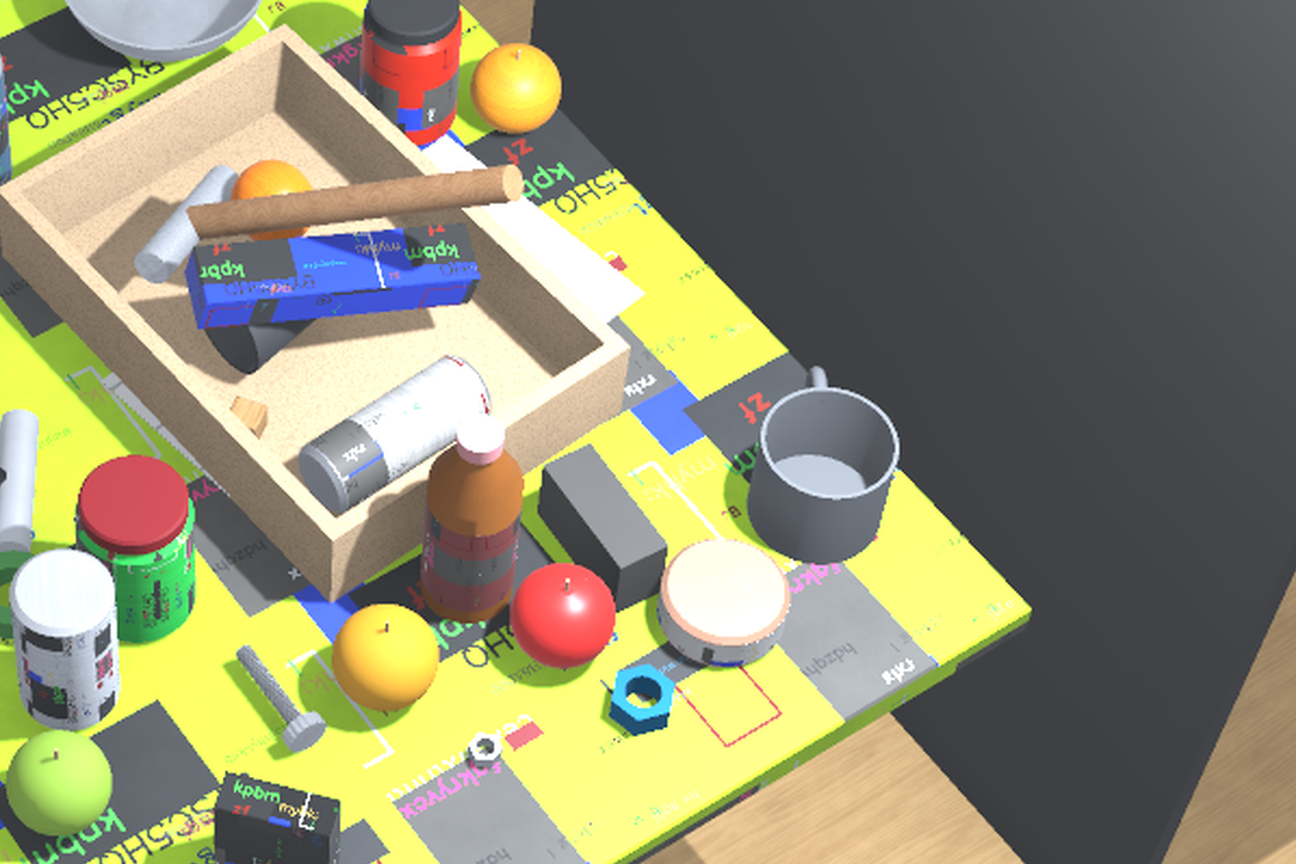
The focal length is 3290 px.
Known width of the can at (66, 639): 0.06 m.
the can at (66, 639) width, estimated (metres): 0.06
